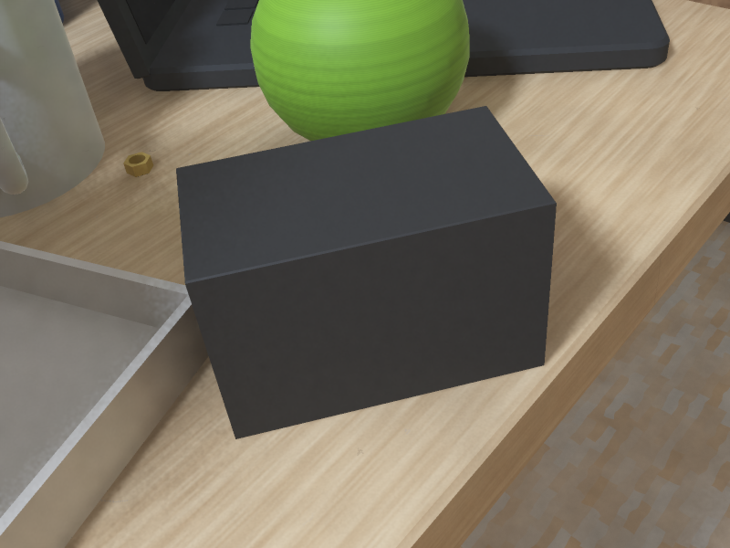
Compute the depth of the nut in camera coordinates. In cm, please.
31.7
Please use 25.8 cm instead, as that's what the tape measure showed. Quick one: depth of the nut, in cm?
25.8
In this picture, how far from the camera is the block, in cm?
15.2
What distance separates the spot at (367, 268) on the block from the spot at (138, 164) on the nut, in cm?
13.4
